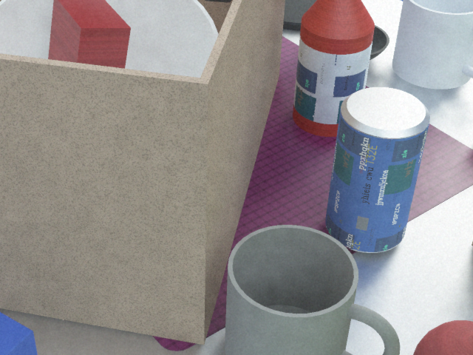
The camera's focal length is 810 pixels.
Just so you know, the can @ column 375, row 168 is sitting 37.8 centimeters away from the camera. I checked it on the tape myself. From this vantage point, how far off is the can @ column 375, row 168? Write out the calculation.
Depth ≈ 37.8 cm (from the question)
So the depth is 37.8 cm.
